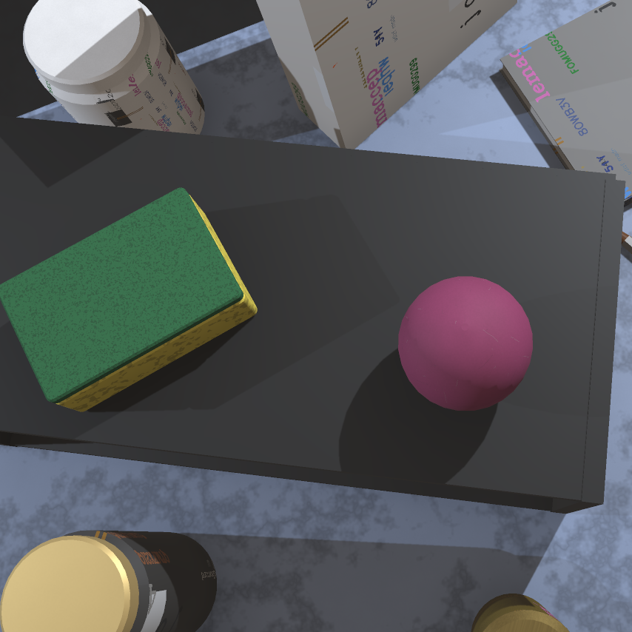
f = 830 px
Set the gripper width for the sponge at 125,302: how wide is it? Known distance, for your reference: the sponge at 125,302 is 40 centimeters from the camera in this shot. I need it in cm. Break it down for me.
Depth = 40.0 cm (as stated)
Endpoints: (87, 237), (159, 367)
Apparent size = sqrt((159 - 87)^2 + (367 - 237)^2) = 149 px
Physical size = depth * apparent size / focal length = 40.0 * 149 / 830 = 7.2 cm
